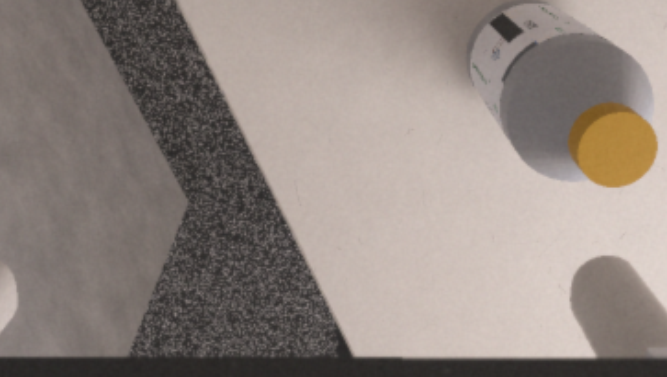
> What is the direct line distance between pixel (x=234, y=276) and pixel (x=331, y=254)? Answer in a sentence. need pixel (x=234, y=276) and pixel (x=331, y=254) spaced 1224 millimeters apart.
The 3D distance between pixel (x=234, y=276) and pixel (x=331, y=254) comes to 1014 millimeters.
